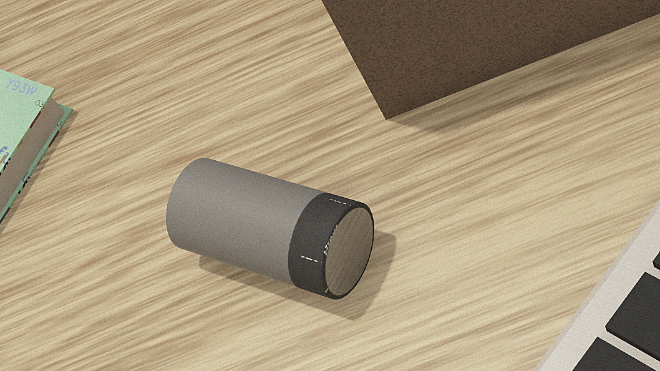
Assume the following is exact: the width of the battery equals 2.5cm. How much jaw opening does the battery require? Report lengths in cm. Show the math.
True span = 2.5 cm (your figure)
So the width is 2.5 cm.
